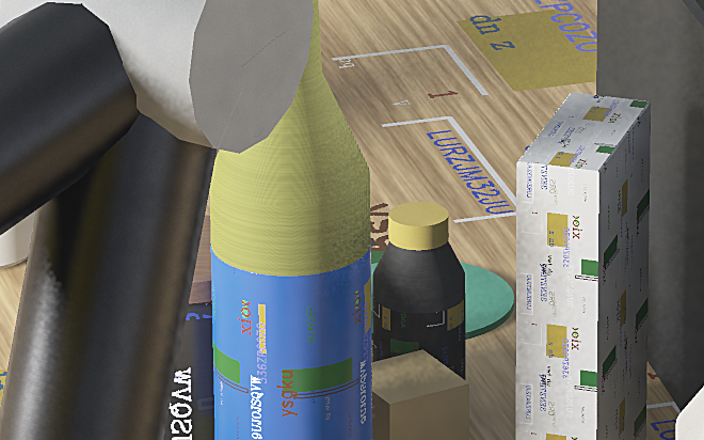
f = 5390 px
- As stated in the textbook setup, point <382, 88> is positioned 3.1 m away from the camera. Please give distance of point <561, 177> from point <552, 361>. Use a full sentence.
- The Euclidean distance from point <561, 177> to point <552, 361> measures 0.1 m.
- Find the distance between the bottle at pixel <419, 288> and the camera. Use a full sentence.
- Seen from the camera, the bottle at pixel <419, 288> lies at a depth of 2.7 m.
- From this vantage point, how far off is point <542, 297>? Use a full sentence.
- The range from the camera to point <542, 297> is 2.6 m.
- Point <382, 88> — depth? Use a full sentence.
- Point <382, 88> is at a depth of 3.1 m.
